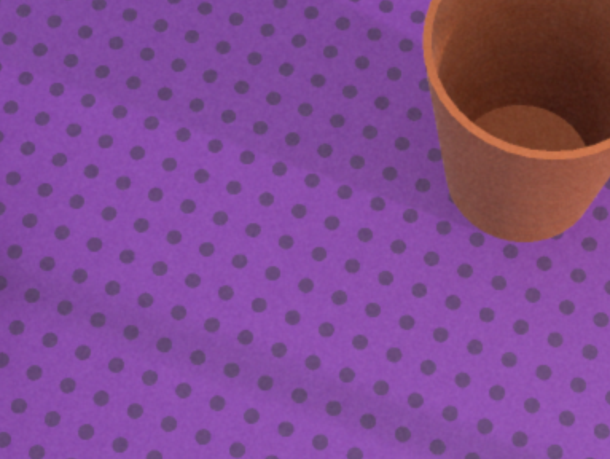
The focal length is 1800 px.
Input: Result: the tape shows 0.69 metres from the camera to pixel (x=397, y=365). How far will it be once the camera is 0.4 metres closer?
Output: 0.29 metres
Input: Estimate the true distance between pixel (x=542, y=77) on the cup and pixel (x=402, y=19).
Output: 0.072 metres
